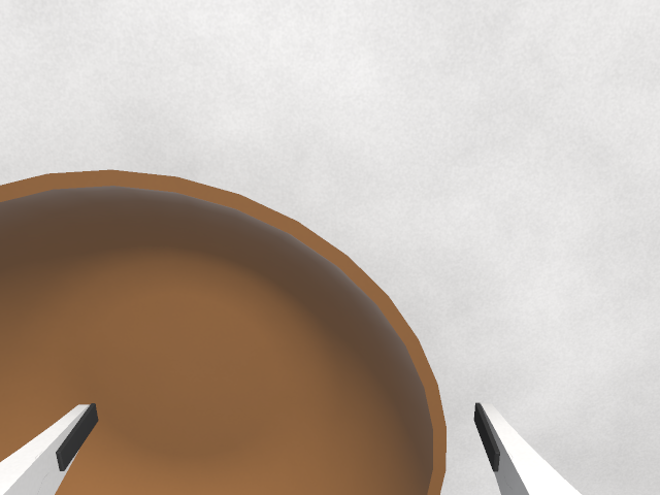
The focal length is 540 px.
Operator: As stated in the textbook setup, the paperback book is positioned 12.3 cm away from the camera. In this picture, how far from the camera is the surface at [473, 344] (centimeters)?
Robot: Its depth is about 15.5 cm.
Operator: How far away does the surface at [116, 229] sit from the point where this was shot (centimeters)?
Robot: I'd estimate 12.9 cm.
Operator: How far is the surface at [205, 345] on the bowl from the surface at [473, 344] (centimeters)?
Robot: The distance is about 7.6 cm.
